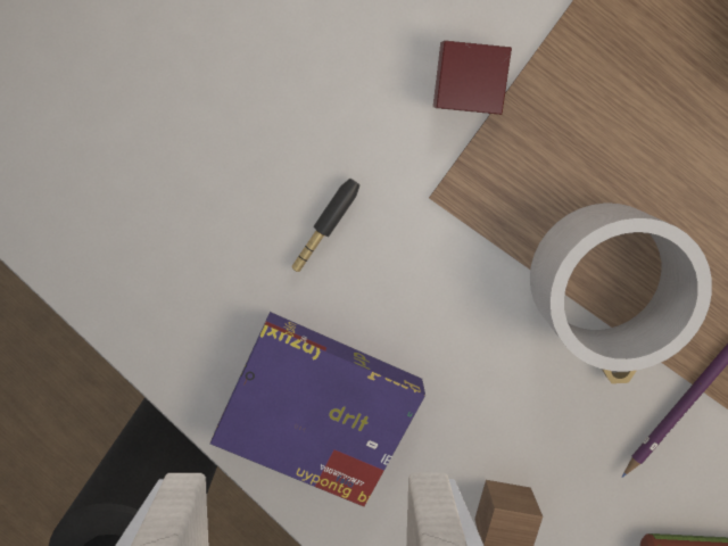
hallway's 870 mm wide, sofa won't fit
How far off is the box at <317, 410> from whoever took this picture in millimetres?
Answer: 424 mm
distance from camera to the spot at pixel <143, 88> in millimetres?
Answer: 395 mm
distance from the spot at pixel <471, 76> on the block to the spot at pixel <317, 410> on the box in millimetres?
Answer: 222 mm
